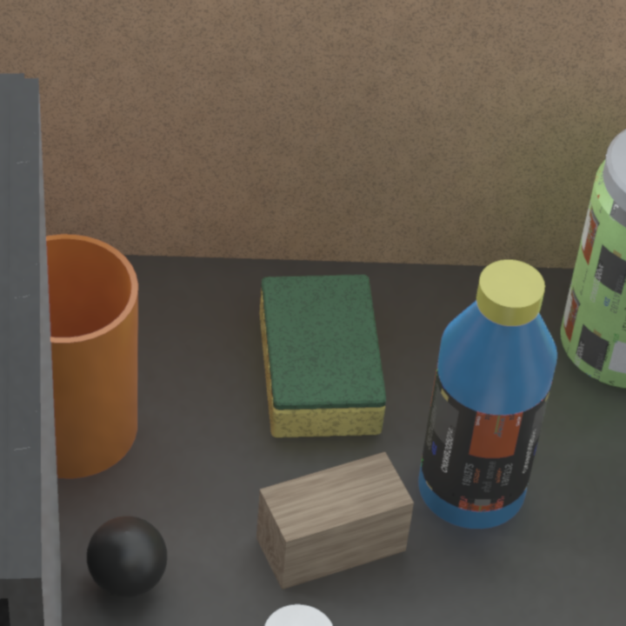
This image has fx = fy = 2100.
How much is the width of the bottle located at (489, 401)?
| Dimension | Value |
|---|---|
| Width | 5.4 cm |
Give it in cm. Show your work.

Actual size ≈ 5.4 cm (your figure)
No estimate is needed, so the answer is 5.4 cm.
